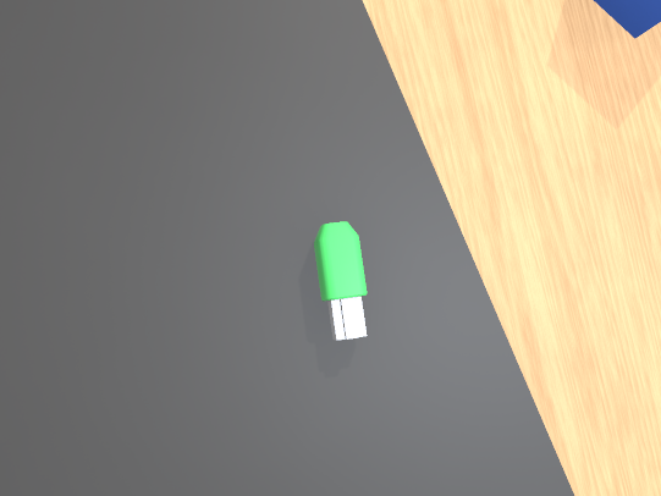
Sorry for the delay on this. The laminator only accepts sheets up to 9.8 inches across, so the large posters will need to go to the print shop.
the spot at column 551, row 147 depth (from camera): 9.7 inches
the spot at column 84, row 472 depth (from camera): 7.6 inches
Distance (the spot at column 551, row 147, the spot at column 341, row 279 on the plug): 4.4 inches
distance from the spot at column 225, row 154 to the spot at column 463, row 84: 4.1 inches
